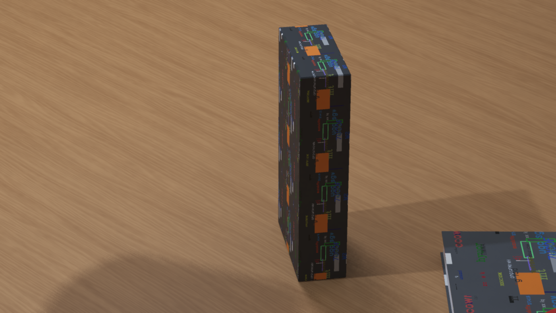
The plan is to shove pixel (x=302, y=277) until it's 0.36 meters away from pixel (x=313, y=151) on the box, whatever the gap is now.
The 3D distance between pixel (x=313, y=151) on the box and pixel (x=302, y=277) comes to 0.11 meters.
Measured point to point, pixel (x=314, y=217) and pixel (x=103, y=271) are 0.17 meters apart.
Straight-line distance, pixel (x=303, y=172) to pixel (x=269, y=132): 0.27 meters.
